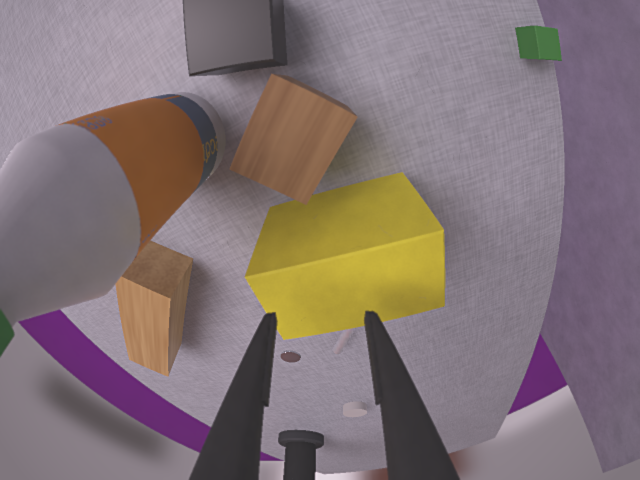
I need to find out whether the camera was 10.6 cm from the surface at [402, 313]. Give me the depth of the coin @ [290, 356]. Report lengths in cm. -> ~27.6 centimeters
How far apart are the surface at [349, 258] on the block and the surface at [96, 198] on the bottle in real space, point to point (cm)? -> ~9.5 centimeters
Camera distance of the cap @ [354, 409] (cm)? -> ~33.6 centimeters
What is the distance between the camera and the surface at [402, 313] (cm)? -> ~13.3 centimeters
